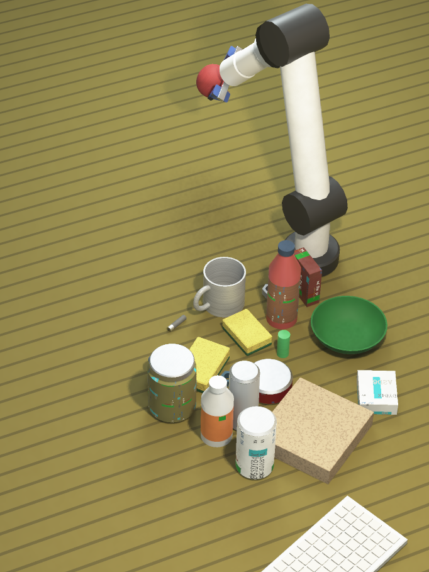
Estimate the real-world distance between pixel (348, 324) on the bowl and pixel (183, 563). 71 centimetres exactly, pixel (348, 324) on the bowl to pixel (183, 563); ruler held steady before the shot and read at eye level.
71 centimetres
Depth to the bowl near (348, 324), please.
337 centimetres
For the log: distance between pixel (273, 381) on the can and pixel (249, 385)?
16 centimetres
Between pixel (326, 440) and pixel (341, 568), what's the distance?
29 centimetres
